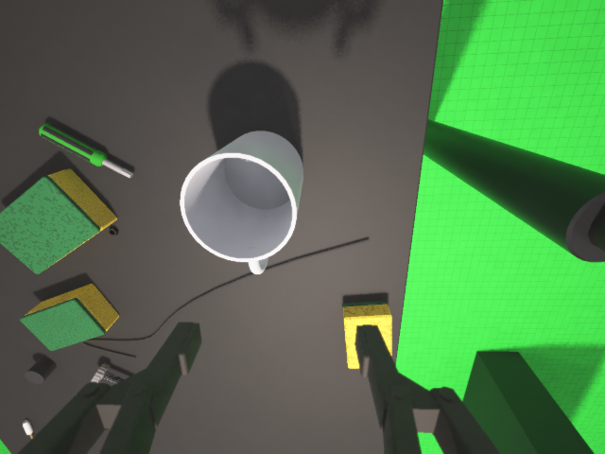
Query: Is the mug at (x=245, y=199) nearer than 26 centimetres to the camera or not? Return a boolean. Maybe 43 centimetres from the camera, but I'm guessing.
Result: false
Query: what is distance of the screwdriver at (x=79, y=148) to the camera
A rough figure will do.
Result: roughly 31 centimetres
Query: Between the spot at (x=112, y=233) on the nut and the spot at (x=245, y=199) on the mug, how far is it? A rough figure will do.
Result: roughly 18 centimetres
